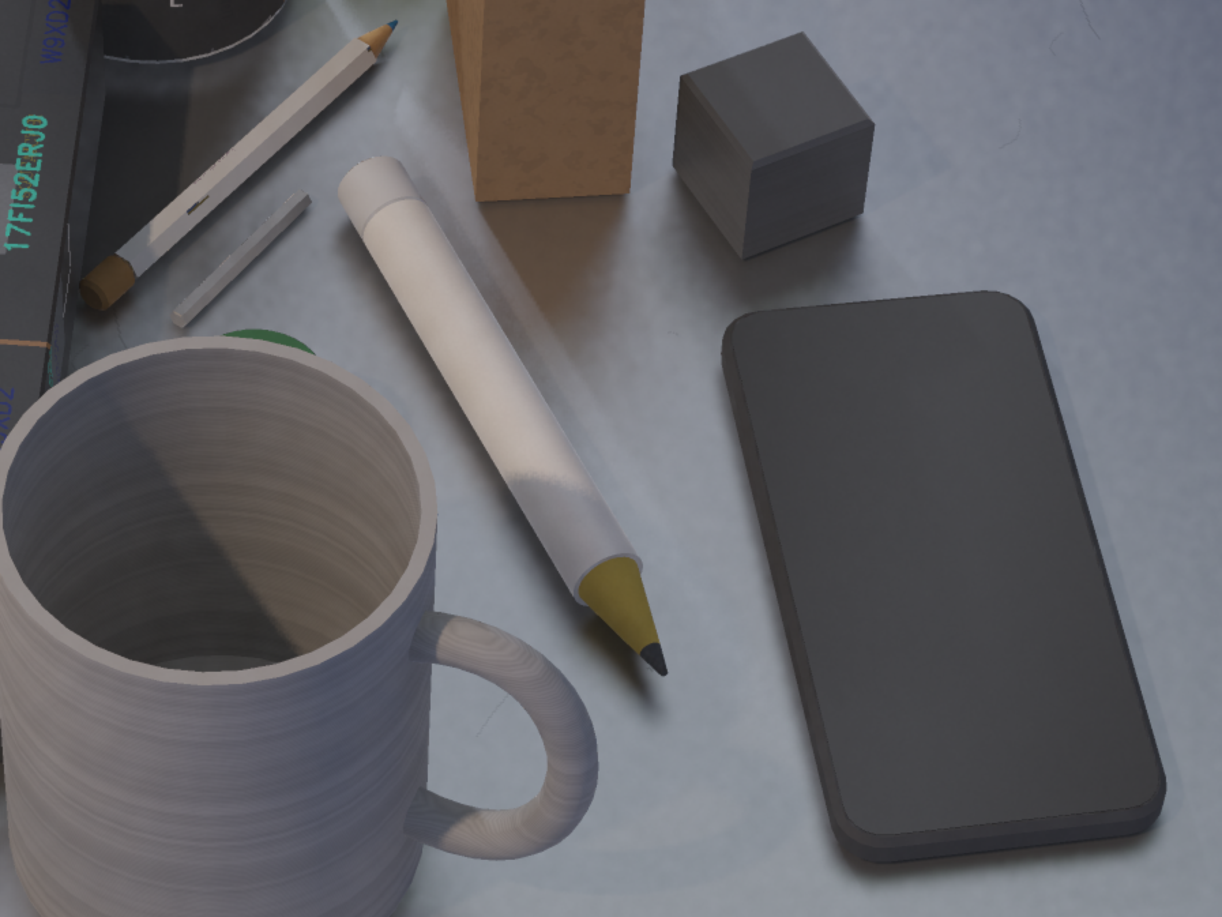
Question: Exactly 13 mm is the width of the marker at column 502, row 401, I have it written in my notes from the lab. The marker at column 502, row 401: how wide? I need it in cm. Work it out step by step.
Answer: True size ≈ 1.3 cm (as stated)
No estimate is needed, so the answer is 1.3 cm.
